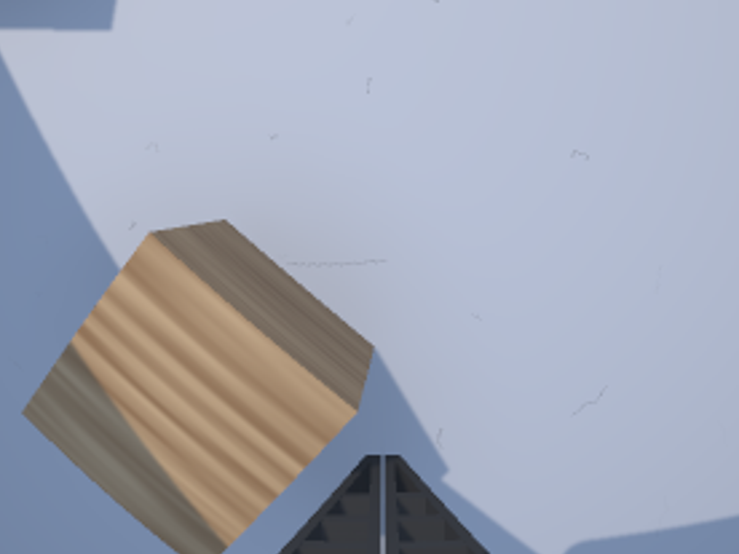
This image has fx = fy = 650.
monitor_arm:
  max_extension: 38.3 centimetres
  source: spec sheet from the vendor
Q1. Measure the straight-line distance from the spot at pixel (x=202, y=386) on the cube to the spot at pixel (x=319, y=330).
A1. 3.2 centimetres

